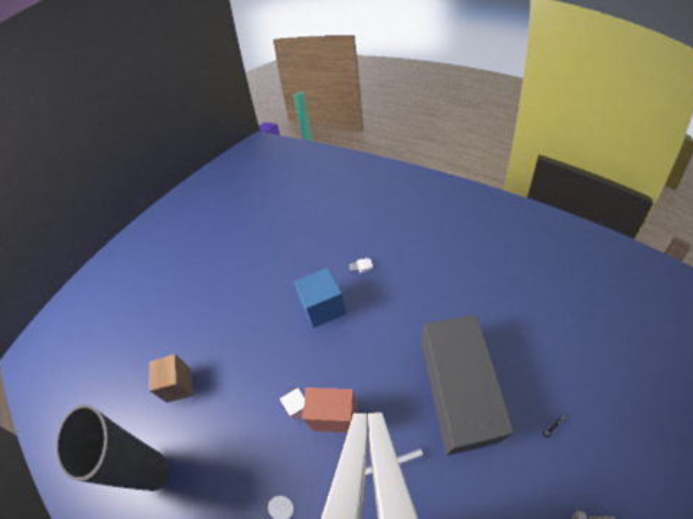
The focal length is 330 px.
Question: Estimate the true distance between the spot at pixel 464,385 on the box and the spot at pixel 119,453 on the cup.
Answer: 316 mm

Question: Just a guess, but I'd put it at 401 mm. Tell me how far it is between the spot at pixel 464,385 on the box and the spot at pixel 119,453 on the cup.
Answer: 316 mm

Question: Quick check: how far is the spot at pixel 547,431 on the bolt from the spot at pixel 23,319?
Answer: 855 mm

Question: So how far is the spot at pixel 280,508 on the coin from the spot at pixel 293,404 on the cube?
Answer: 108 mm

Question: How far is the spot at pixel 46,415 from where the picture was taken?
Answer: 314 mm

